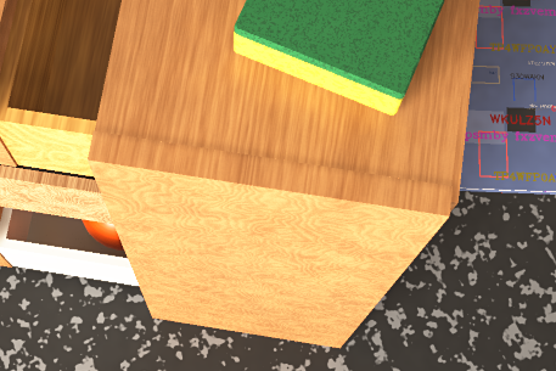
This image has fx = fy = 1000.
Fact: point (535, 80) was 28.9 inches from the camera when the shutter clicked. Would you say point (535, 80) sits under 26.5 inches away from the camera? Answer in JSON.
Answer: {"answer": false}
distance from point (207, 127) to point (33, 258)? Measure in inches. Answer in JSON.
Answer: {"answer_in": 12.3}
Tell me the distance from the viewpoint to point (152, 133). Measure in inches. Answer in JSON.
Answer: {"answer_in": 14.1}
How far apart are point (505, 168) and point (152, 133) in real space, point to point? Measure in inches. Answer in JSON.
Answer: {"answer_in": 16.2}
